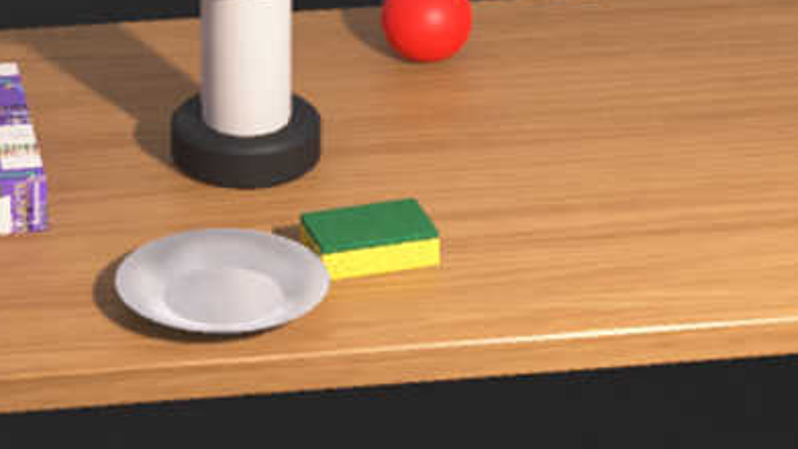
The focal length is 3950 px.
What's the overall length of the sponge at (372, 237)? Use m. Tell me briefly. It's about 0.09m long.
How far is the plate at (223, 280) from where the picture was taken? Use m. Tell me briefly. 2.8m, roughly.
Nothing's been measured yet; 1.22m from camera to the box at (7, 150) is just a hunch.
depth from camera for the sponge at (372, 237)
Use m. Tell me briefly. Close to 2.81m.
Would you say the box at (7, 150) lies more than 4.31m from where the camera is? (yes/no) No
